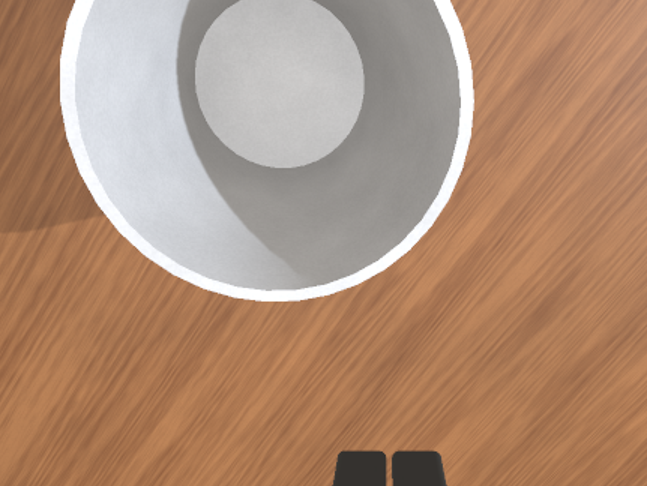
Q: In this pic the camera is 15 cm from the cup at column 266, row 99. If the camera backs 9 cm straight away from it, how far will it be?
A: 24 cm
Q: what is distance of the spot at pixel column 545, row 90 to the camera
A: 15.5 cm
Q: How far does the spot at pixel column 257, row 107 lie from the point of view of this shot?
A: 15.1 cm
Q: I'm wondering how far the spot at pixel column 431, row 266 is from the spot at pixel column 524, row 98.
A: 5.2 cm
